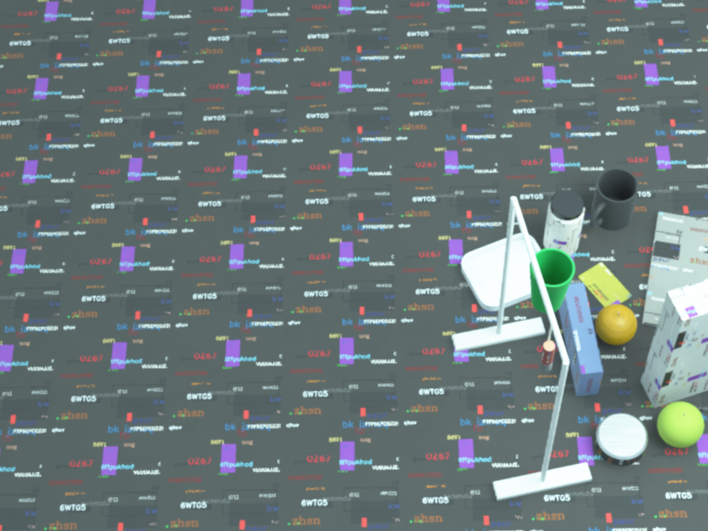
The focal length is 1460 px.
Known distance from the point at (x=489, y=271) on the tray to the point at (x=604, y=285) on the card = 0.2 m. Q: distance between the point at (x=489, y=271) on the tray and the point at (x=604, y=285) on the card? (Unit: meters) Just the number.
0.2

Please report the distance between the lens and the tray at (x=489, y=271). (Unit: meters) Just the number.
2.6

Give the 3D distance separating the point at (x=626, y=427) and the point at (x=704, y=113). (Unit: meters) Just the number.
0.7

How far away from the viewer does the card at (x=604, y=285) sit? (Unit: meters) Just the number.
2.5

